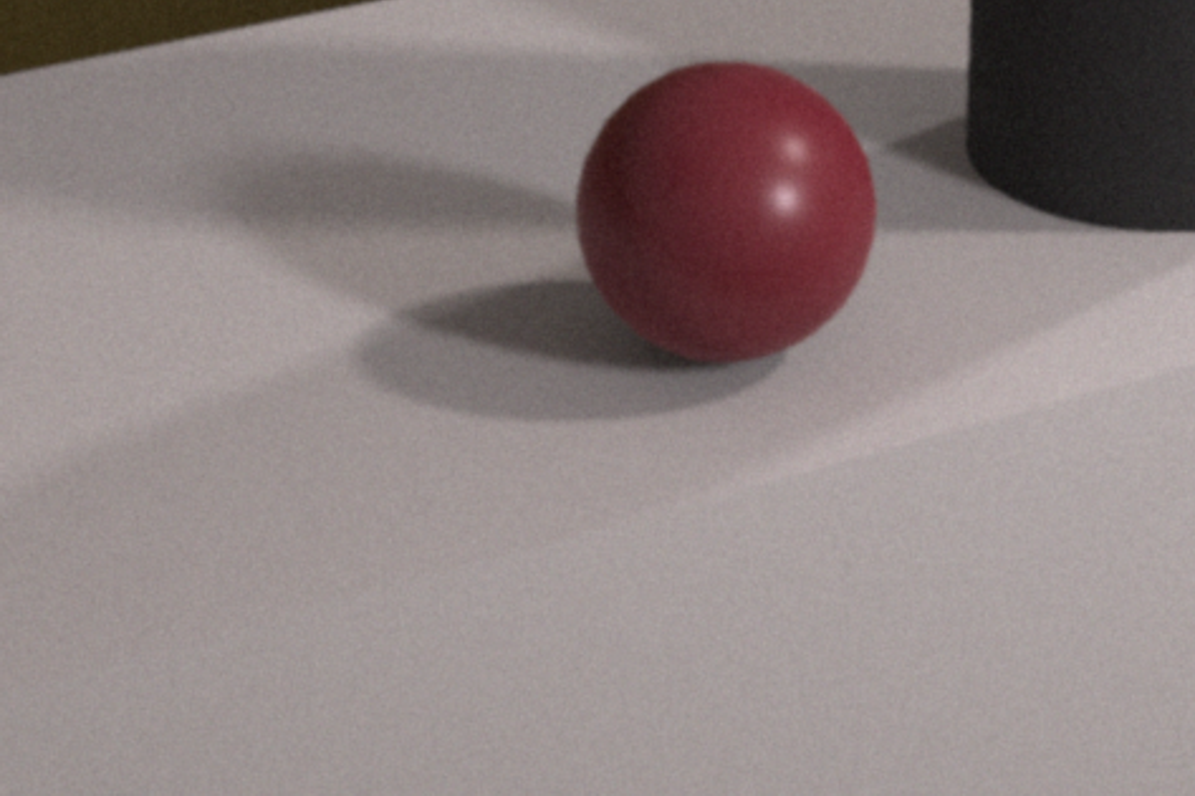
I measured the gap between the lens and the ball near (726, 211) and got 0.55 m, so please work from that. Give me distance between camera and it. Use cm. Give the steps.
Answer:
Depth ≈ 55.0 cm (given)
So the depth is 55.0 cm.
